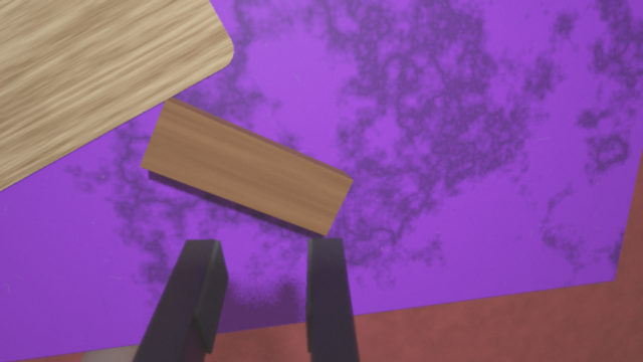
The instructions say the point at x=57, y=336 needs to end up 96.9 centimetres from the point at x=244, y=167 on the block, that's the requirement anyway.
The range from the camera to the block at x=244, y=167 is 19 centimetres.
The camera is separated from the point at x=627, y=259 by 125.8 centimetres.
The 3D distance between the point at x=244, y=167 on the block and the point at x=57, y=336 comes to 14.5 centimetres.
